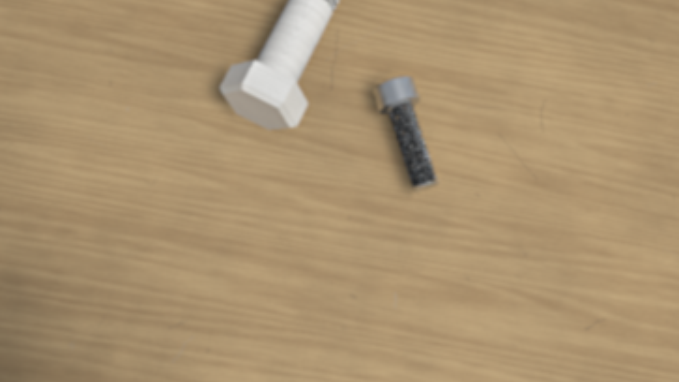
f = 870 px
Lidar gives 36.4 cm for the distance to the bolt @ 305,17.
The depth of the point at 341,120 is 38.2 cm.
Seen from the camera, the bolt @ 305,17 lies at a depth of 36.4 cm.
